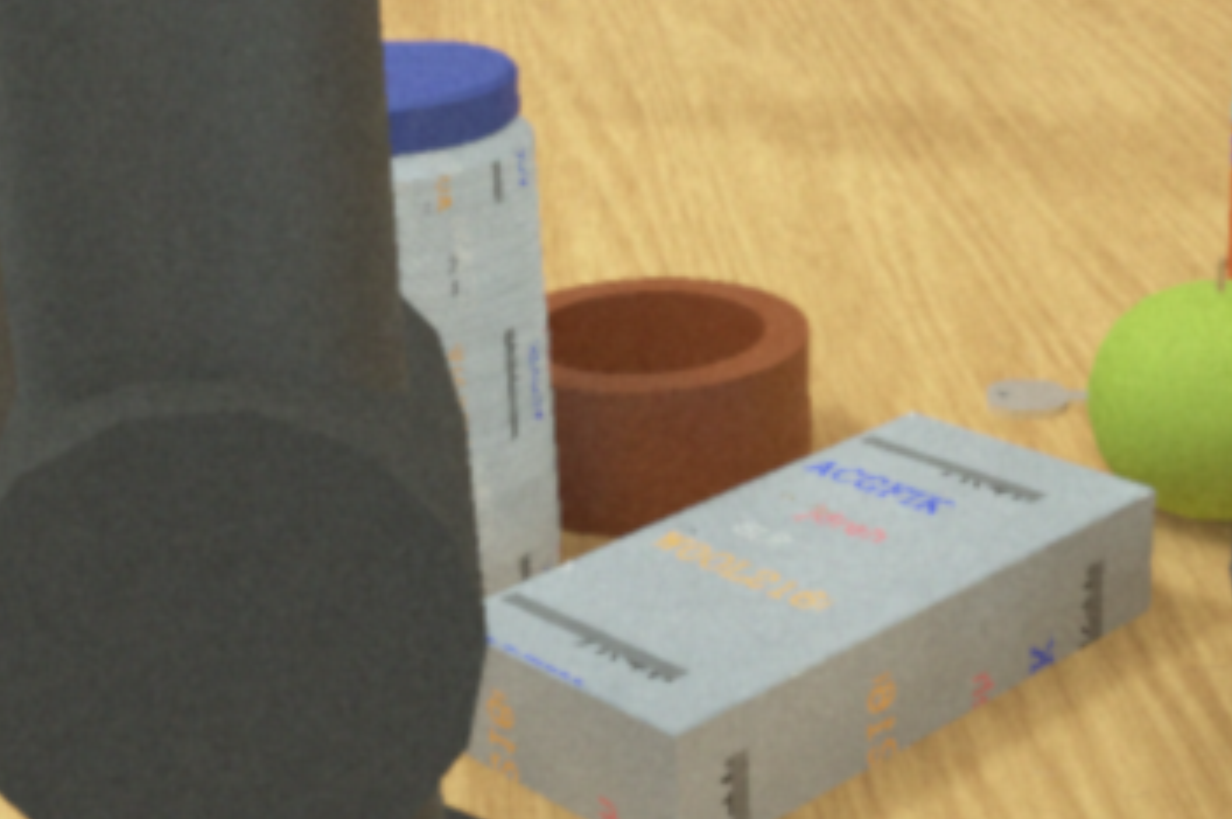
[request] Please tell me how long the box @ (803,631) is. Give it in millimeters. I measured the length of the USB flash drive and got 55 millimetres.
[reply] 195 millimetres
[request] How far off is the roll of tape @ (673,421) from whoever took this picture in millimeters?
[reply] 724 millimetres
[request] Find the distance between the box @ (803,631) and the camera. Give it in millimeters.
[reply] 595 millimetres
